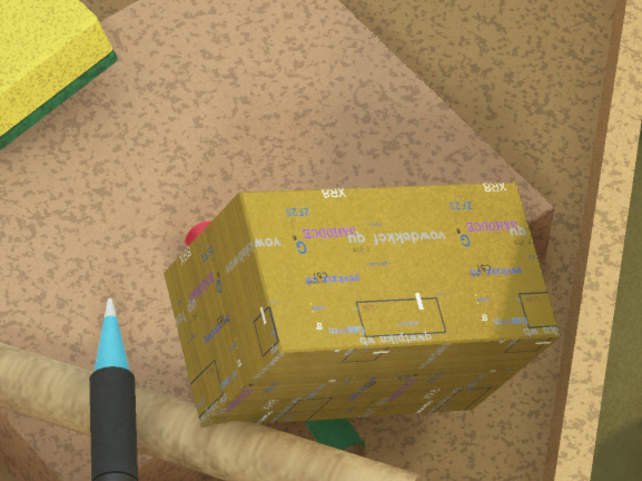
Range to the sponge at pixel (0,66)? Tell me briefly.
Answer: The depth is 1.49 meters.
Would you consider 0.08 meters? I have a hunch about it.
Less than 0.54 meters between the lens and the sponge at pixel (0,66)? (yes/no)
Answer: no
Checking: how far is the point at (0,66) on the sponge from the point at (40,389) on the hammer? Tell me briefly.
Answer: That's roughly 0.17 meters.
